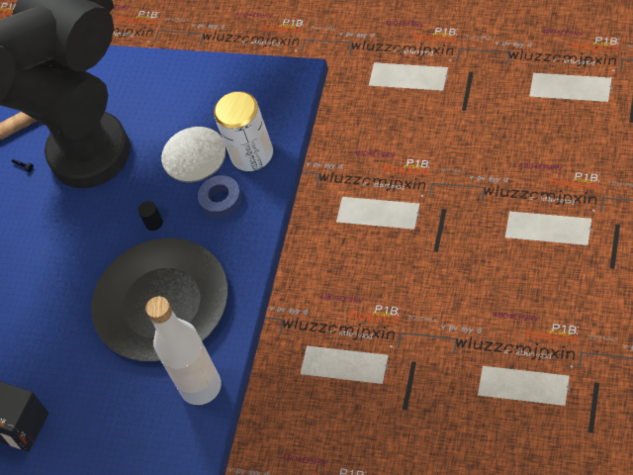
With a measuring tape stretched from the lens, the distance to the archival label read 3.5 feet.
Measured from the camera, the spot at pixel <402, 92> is 11.1 feet away.
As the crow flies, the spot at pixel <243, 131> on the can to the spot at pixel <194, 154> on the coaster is 0.5 feet.
